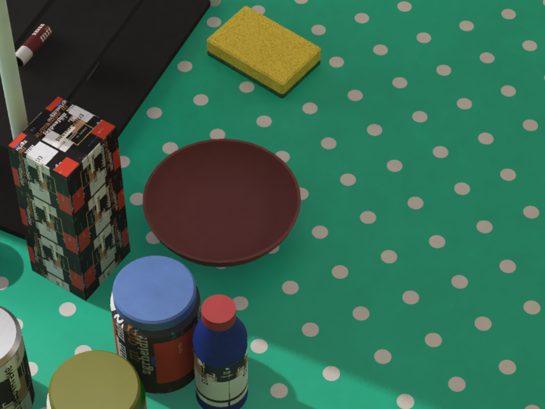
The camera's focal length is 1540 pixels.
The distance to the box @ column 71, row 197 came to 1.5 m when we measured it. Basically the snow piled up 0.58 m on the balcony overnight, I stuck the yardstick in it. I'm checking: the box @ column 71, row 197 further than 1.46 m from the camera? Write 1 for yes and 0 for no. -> 1
